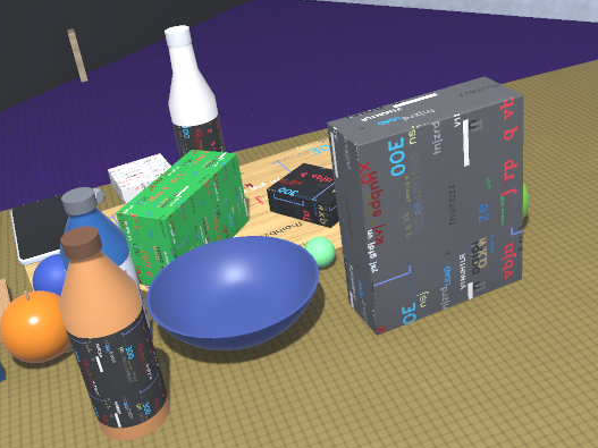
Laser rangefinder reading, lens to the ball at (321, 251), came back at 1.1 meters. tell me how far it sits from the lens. 1.1 meters
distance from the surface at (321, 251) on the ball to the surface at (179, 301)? 0.203 meters
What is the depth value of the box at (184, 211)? 1.098 meters
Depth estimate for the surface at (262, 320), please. 1.03 meters
